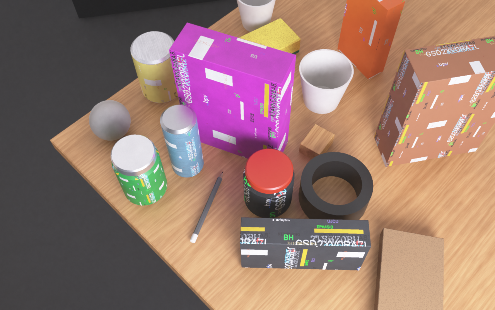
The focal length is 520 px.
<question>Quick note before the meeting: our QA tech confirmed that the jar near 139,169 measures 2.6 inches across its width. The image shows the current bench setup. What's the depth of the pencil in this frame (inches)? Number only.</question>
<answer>31.3</answer>
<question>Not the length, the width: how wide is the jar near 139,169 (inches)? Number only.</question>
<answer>2.6</answer>
